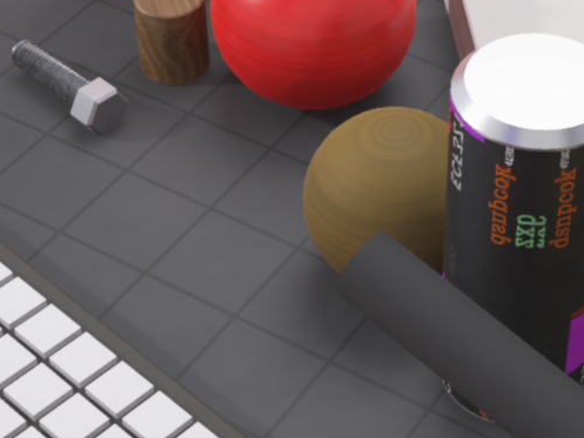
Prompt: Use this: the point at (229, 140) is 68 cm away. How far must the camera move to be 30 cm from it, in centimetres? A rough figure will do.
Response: 38 cm

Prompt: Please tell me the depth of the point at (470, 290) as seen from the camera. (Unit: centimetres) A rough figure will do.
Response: roughly 53 cm

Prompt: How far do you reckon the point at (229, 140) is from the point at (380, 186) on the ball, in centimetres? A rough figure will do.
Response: roughly 12 cm

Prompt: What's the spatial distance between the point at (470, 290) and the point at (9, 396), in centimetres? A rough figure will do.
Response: roughly 16 cm

